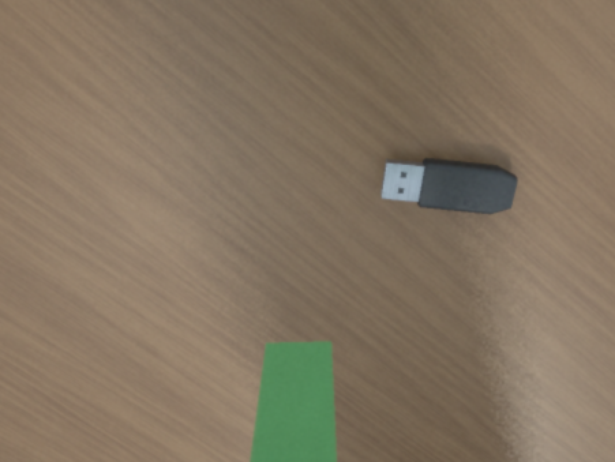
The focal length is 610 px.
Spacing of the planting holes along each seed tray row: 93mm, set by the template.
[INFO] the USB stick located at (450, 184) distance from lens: 189mm.
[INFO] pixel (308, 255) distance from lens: 209mm.
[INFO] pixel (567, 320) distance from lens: 218mm.
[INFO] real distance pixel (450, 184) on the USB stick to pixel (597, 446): 130mm.
